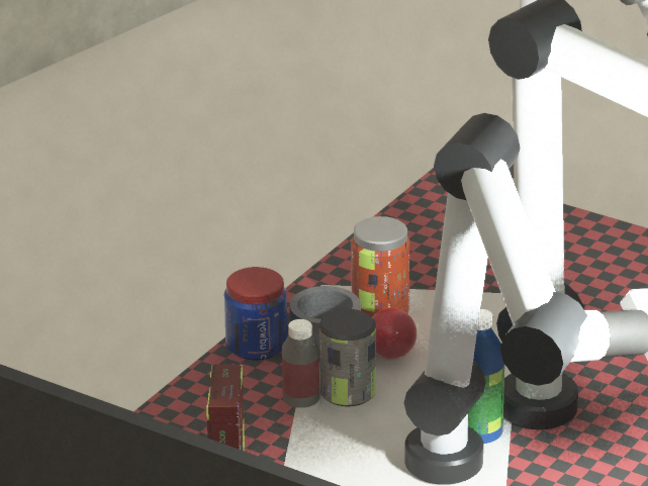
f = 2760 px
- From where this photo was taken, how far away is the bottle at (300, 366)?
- Looks like 3.59 m.
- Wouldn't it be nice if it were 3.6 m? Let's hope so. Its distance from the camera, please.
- That's 3.59 m.
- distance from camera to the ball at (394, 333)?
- About 3.68 m.
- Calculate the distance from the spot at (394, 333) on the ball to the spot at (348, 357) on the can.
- Around 0.12 m, point to point.
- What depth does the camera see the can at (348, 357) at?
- Close to 3.58 m.
